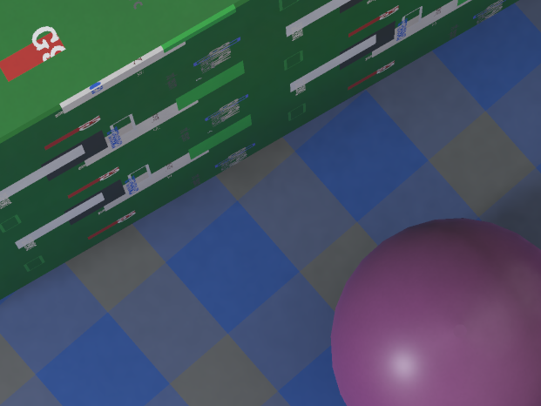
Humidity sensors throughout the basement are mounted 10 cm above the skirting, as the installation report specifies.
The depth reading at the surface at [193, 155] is 90.7 cm.
